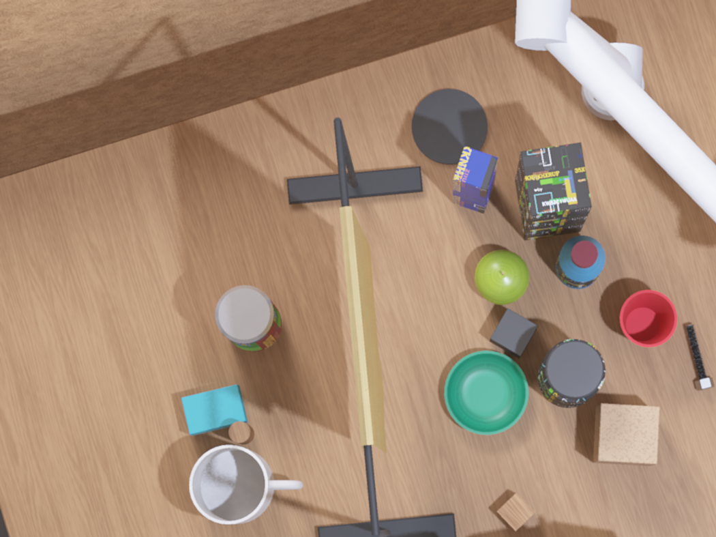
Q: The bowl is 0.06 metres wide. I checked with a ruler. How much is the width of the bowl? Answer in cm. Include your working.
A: Physical size = 6.0 cm (given)
There's nothing to calculate: the width is 6.0 cm.
